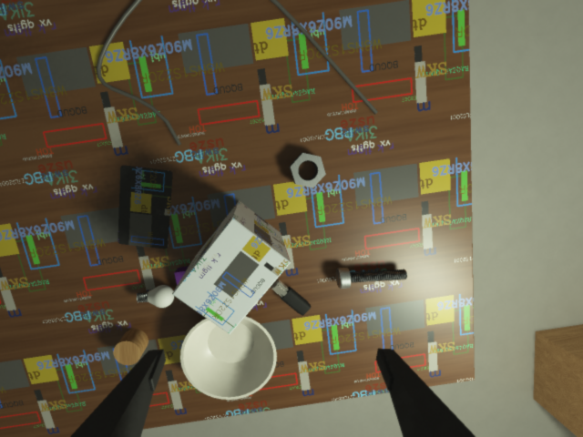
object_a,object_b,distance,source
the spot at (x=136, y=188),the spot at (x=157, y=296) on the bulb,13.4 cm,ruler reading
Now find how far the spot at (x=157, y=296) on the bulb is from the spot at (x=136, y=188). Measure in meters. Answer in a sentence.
The straight-line distance between the spot at (x=157, y=296) on the bulb and the spot at (x=136, y=188) is 0.134 metres.

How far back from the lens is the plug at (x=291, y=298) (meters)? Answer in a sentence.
The scene depth at the plug at (x=291, y=298) is 0.395 metres.

